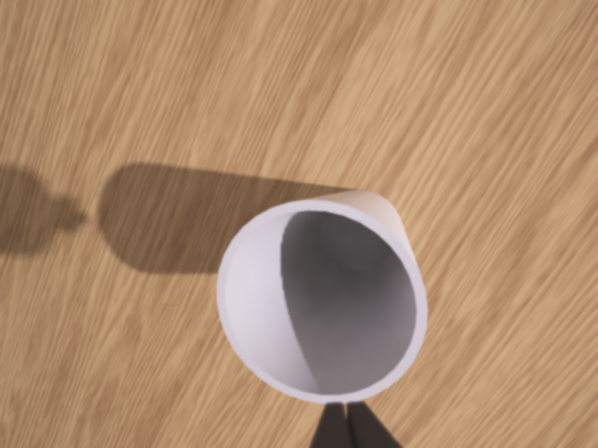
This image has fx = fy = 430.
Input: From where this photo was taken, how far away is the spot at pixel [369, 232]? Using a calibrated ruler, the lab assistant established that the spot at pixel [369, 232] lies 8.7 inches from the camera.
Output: That's given as 8.7 inches.
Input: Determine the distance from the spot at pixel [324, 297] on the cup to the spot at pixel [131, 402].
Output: It comes to 7.2 inches.
